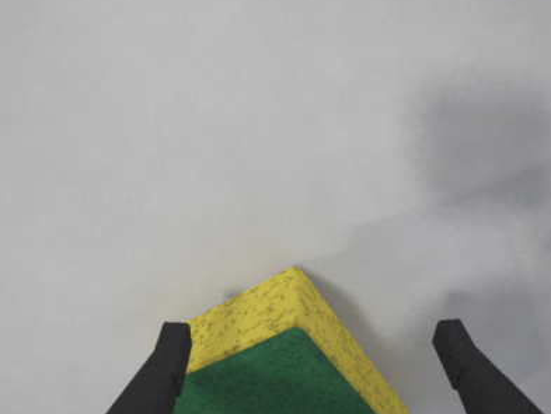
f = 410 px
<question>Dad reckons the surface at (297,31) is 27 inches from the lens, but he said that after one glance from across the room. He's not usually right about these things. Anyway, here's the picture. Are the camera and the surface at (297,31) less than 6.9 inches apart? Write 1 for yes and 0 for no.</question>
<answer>1</answer>
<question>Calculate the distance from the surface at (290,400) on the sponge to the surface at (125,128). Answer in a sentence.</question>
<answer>The distance is about 3.9 inches.</answer>
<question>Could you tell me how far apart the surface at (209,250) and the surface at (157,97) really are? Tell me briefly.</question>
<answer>Somewhere around 2.1 inches.</answer>
